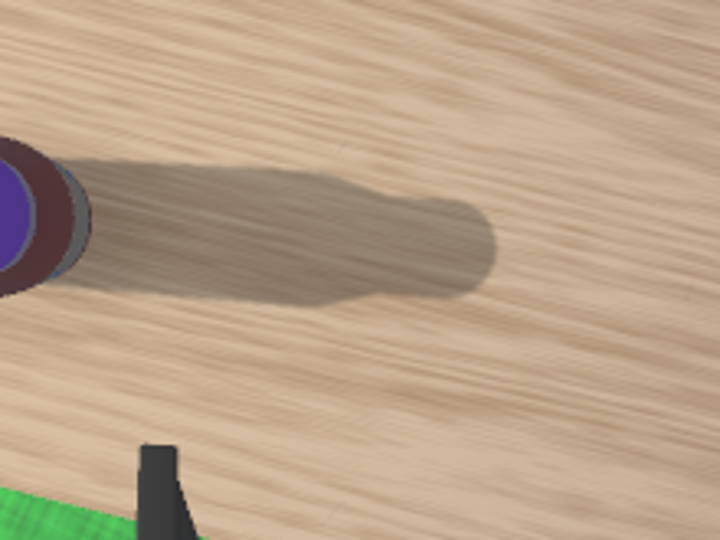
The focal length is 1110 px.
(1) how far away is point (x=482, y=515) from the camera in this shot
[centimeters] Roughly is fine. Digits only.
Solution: 39
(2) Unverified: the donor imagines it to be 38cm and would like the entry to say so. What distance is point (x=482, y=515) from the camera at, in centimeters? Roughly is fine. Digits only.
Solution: 39
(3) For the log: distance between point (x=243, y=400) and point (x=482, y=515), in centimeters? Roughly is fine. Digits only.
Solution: 9
